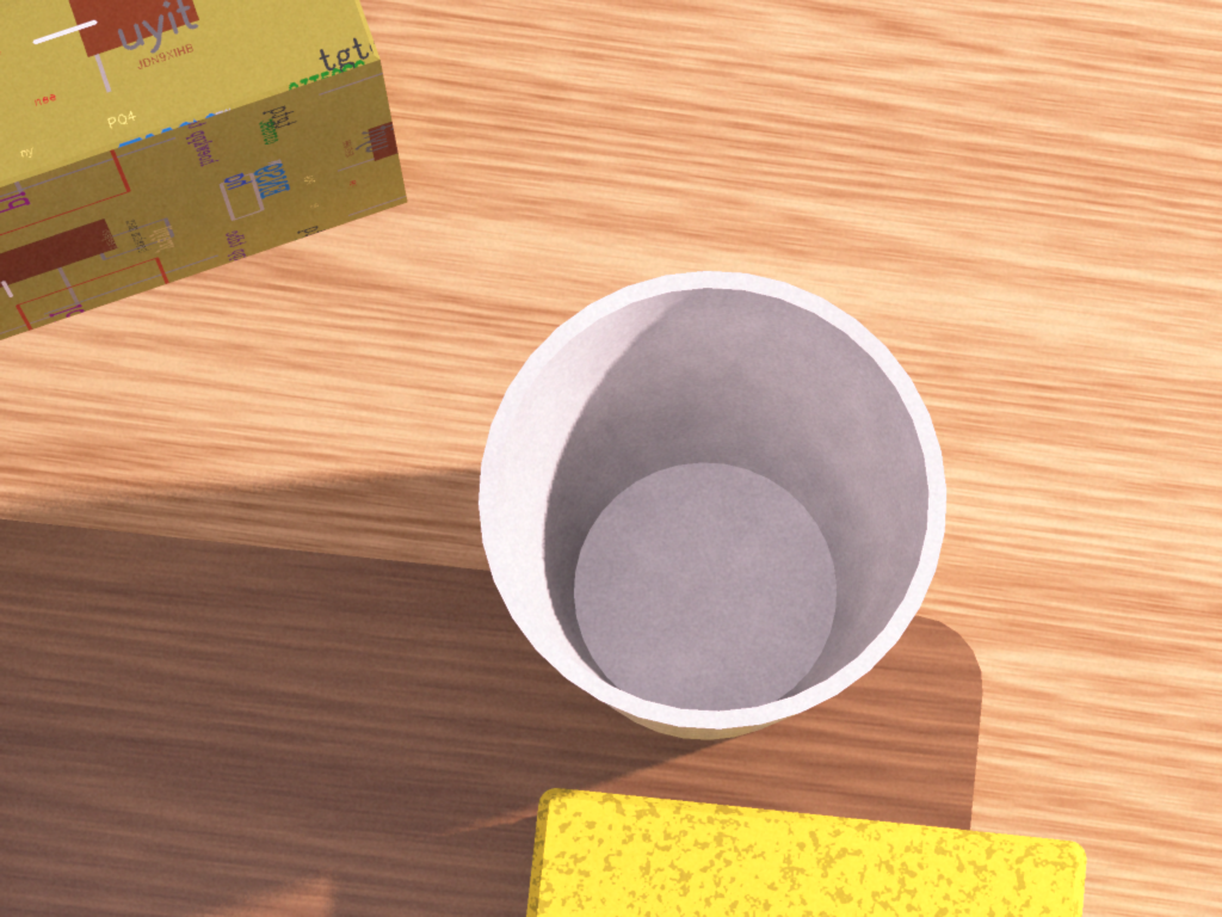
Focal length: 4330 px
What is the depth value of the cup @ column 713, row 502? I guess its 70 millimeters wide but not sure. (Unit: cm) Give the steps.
Physical span ≈ 8.0 cm
Opposite edges: (546, 341), (880, 658)
Span in the image = √((880 − 546)² + (658 − 341)²) = 460 px
Distance = focal length × physical span / span in the image = 4330 × 8.0 / 460 = 75.3 cm
